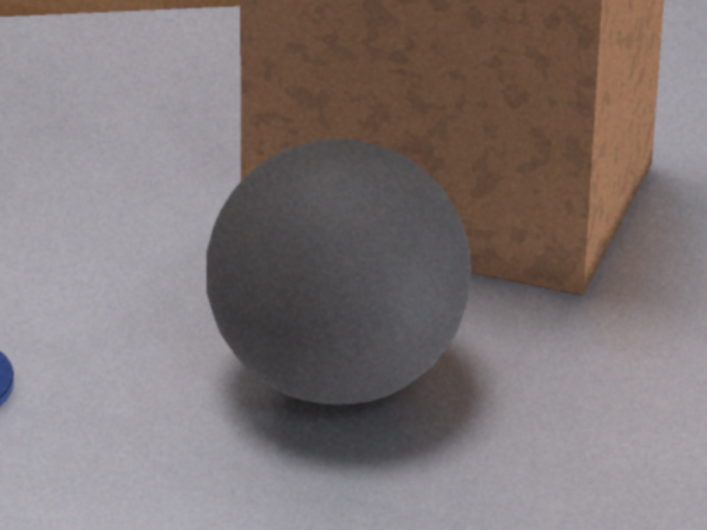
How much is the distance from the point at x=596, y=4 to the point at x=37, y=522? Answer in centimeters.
12.2
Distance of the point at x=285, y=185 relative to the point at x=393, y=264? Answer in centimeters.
2.2
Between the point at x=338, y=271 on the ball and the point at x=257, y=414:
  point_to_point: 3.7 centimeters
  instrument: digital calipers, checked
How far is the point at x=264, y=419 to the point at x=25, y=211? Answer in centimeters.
7.5
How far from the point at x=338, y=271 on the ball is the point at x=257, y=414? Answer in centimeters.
3.7
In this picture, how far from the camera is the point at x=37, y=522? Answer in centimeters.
56.3
